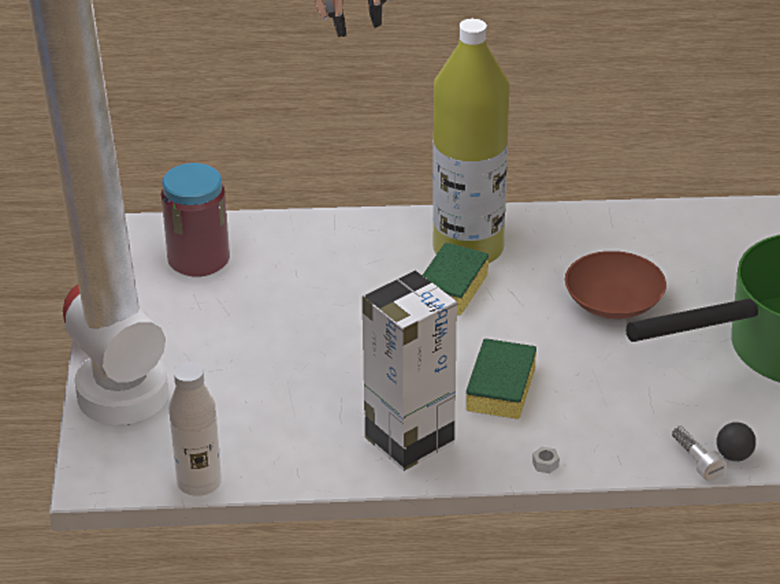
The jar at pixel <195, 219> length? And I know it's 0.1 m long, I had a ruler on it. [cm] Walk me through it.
Physical size ≈ 10.0 cm (your figure)
No estimate is needed, so the answer is 10.0 cm.
